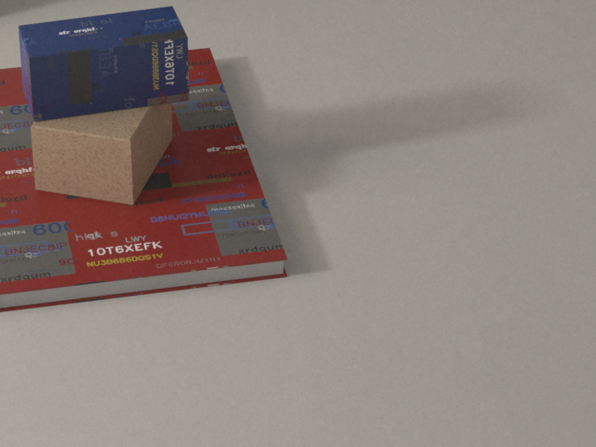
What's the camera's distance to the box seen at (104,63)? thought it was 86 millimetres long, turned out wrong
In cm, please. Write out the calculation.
Actual span ≈ 8.3 cm
Endpoints: (22, 74), (187, 52)
Span in the image = √((187 - 22)² + (74 - 52)²) = 166 px
Focal length ≈ 1990 px
Depth = focal length · actual span / span in the image = 1990 · 8.3 / 166 = 99.5 cm
